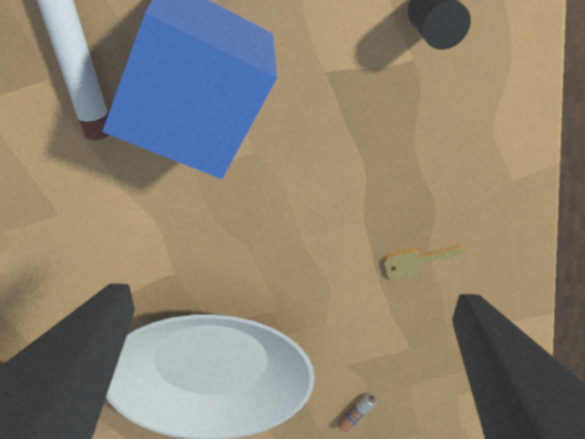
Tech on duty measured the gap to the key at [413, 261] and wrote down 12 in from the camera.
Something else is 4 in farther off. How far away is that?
Going by the figure you gave, it's 16 in.
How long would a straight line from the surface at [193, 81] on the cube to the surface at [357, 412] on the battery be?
The segment joining the surface at [193, 81] on the cube and the surface at [357, 412] on the battery has a length of 12.1 in.
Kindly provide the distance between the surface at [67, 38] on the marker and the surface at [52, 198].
The distance from the surface at [67, 38] on the marker to the surface at [52, 198] is 3.8 in.
